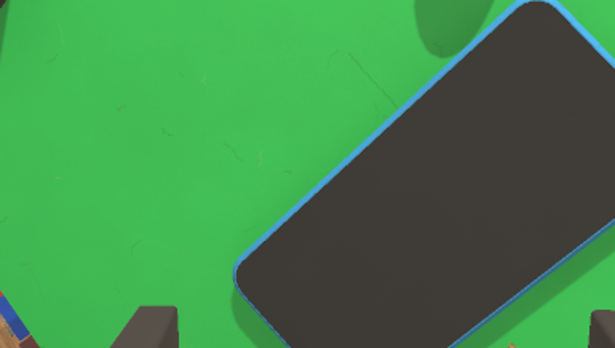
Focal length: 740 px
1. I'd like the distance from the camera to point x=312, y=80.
Estimated at 10.1in.
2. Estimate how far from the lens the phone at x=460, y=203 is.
Estimated at 9.5in.
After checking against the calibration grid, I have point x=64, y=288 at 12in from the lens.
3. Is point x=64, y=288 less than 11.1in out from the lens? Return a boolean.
false
